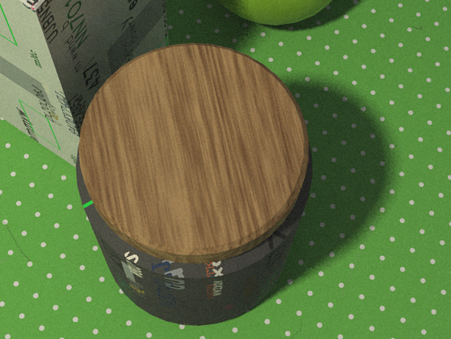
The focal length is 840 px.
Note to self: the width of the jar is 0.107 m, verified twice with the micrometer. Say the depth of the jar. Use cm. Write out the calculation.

Real size ≈ 10.7 cm (given)
Edge pixels: (91, 226), (307, 136)
Size in pixels = √((307 - 91)² + (226 - 136)²) = 234 px
Depth = focal length × real size / size in pixels = 840 × 10.7 / 234 = 38.4 cm
